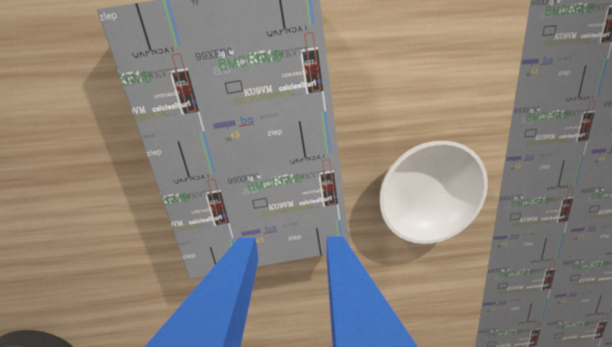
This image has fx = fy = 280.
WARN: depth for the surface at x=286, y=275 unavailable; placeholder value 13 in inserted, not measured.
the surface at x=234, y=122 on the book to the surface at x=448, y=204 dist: 8 in
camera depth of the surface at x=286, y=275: 10.8 in
